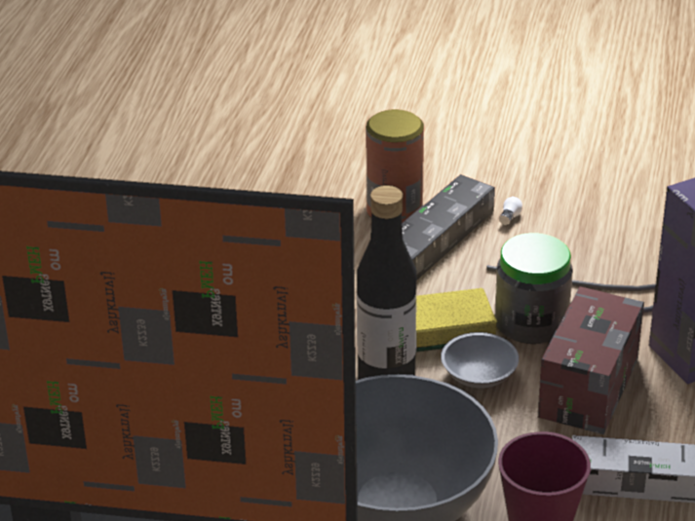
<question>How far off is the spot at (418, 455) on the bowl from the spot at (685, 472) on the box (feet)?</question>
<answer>0.8 ft</answer>
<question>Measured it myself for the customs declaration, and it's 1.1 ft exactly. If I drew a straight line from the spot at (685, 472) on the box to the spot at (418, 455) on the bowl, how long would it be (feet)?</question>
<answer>1.1 ft</answer>
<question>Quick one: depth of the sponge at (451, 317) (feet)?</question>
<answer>8.1 ft</answer>
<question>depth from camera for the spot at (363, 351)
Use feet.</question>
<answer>7.8 ft</answer>
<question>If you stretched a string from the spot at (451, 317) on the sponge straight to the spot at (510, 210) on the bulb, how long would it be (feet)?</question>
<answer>1 ft</answer>
